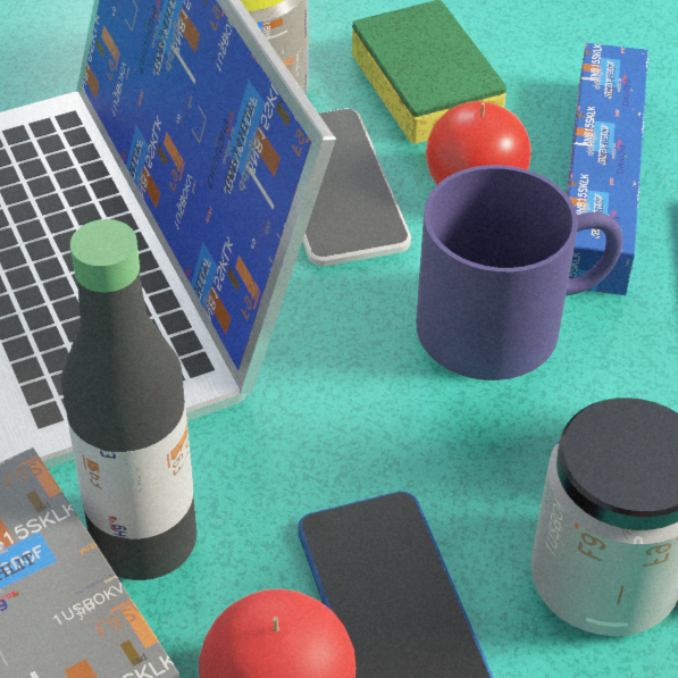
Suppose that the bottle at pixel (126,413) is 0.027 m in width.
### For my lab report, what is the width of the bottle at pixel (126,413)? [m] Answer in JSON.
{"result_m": 0.027}

